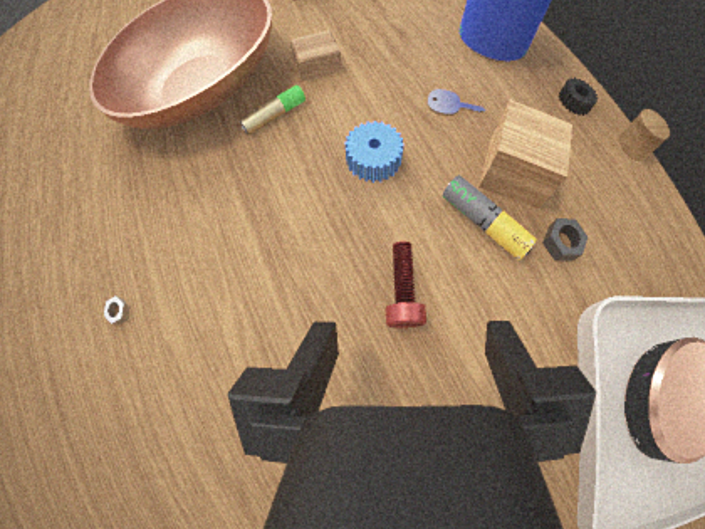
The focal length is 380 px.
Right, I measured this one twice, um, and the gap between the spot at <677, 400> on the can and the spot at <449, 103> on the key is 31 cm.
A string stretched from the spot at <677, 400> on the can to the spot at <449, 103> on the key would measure 31 cm.
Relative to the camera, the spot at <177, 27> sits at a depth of 34 cm.
